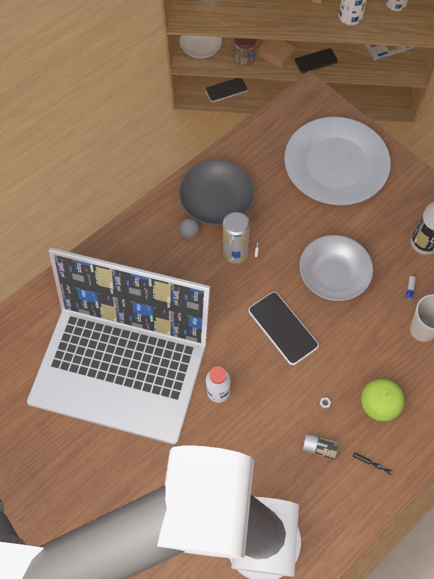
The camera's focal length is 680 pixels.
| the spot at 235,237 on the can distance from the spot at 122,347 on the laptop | 32 cm. |
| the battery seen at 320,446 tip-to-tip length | 6 cm. |
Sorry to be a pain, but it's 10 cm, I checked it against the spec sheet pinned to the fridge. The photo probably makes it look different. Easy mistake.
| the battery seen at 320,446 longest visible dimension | 10 cm. |
